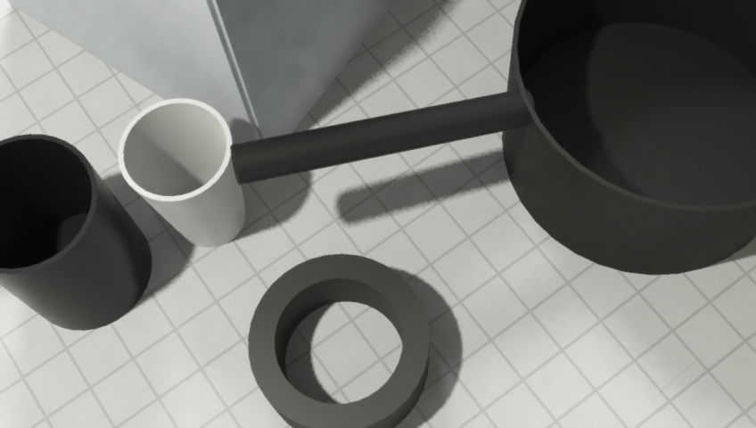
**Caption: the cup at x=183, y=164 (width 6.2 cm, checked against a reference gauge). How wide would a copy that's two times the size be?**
It works out to 12.4 cm.

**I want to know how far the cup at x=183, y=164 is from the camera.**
Depth: 61.3 cm.

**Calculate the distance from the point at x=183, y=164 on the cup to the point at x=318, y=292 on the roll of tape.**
It comes to 12.5 cm.

